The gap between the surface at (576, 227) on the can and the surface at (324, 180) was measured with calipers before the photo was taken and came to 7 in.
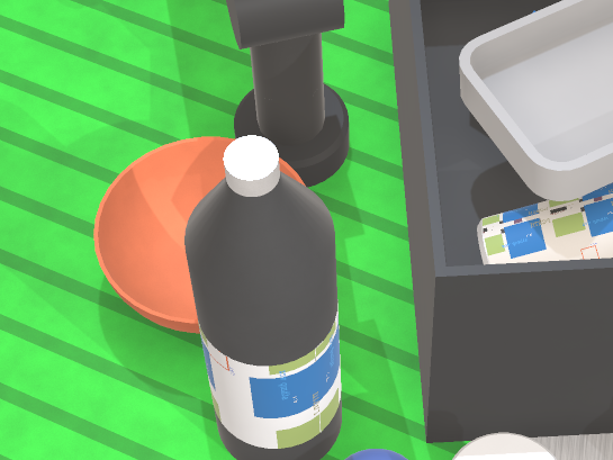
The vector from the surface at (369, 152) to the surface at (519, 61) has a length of 5 in.
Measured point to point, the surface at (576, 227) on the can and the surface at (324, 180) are 7 in apart.
